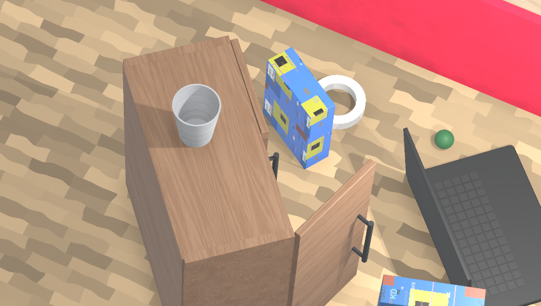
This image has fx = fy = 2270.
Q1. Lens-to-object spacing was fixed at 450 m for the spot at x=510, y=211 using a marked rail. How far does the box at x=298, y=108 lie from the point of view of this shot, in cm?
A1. 439 cm

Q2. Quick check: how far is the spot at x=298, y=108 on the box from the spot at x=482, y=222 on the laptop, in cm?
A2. 44 cm

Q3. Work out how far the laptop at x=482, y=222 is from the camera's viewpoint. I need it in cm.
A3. 448 cm

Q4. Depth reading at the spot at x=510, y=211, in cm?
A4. That 450 m doesn't fit this picture. I'd estimate 450 cm.

